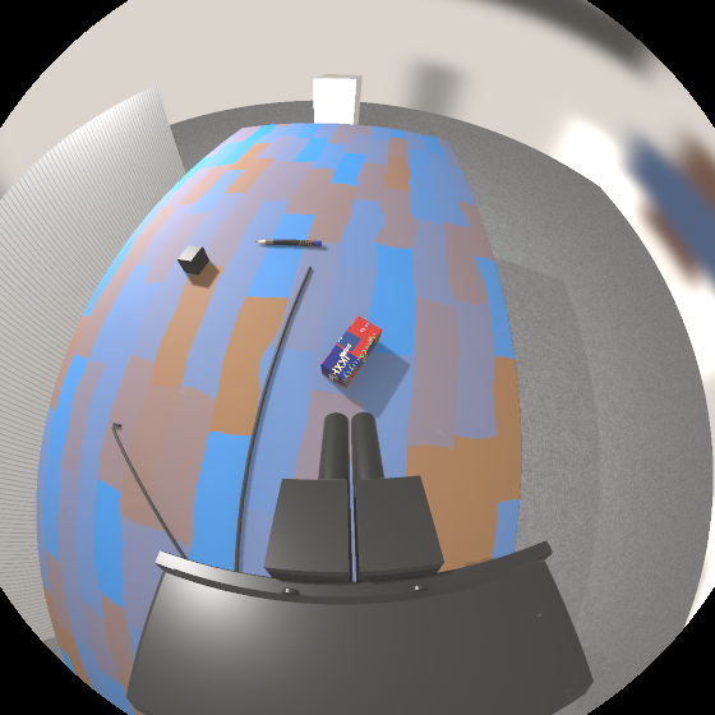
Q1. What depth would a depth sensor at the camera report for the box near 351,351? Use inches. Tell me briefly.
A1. Somewhere near 9 inches.

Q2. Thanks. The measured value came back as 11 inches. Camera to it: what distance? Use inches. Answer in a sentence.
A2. The depth is 11 inches.

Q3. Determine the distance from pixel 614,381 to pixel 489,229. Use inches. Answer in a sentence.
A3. It comes to 59 inches.

